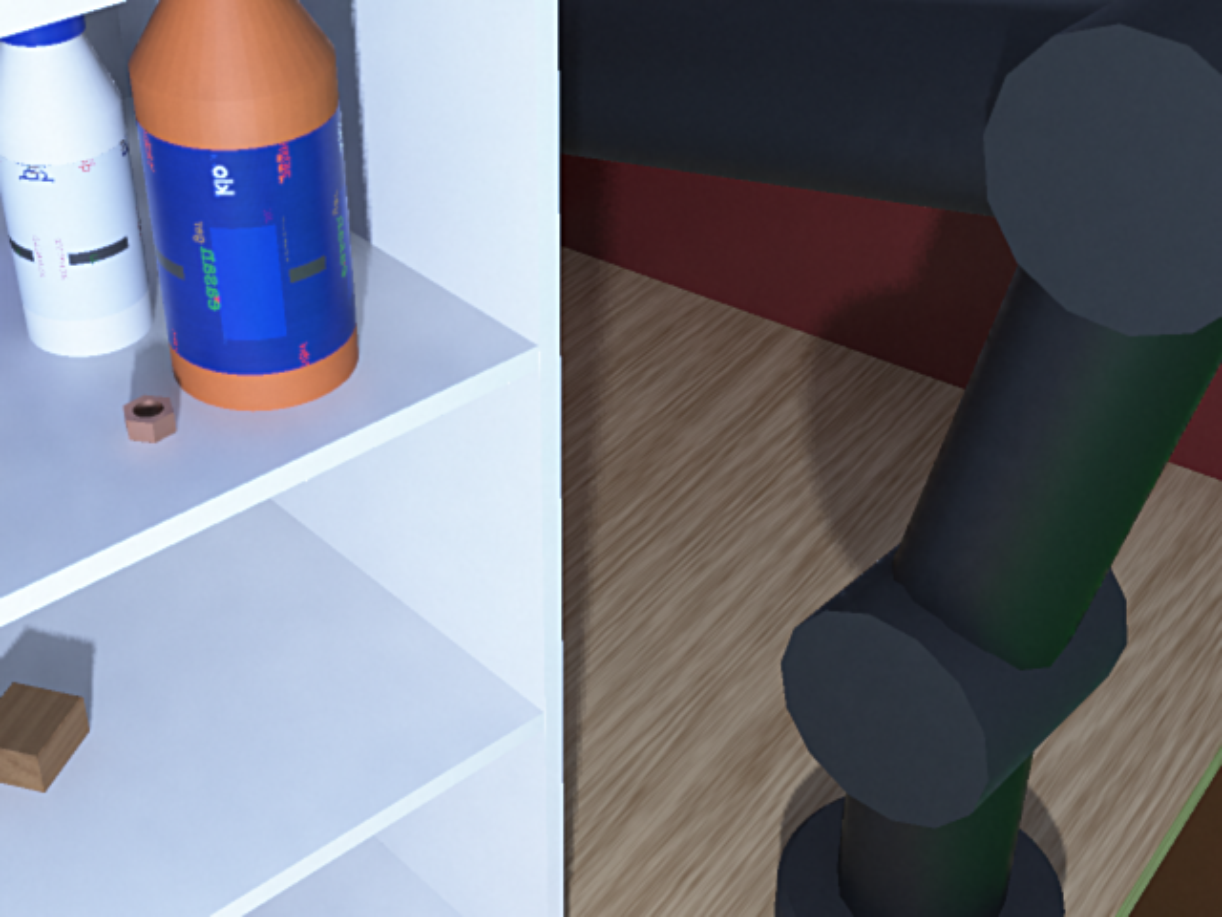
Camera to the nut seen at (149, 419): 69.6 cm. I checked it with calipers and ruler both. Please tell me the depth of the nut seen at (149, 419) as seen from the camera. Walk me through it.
Distance from the camera = 69.6 cm (given)
Answer: 69.6 cm
